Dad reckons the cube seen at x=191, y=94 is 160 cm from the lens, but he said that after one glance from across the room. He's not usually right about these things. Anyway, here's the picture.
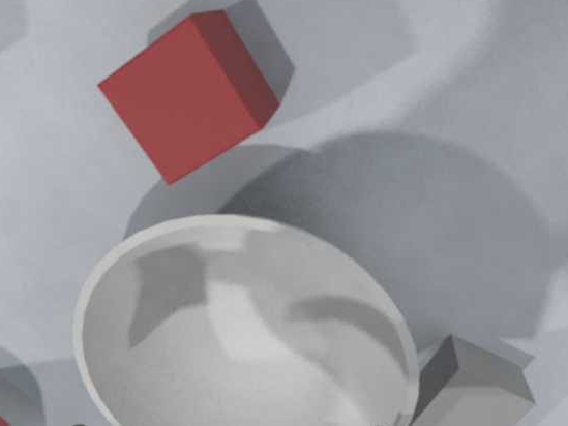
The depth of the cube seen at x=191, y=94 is 12.1 cm.
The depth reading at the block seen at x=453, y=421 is 16.4 cm.
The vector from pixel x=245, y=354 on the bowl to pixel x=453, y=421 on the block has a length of 7.4 cm.
